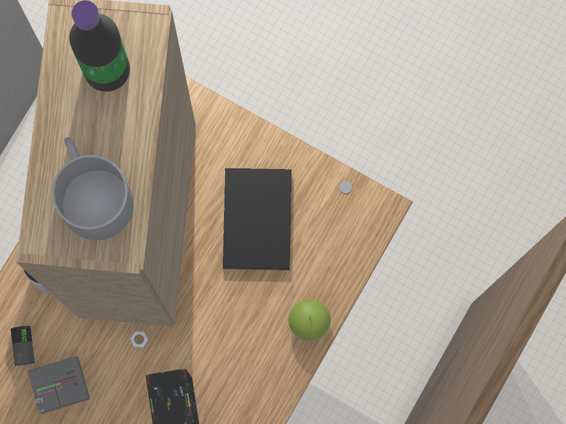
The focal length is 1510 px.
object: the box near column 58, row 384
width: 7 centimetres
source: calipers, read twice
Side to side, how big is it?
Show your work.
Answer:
True size ≈ 7.0 cm (from the question)
So the width is 7.0 cm.
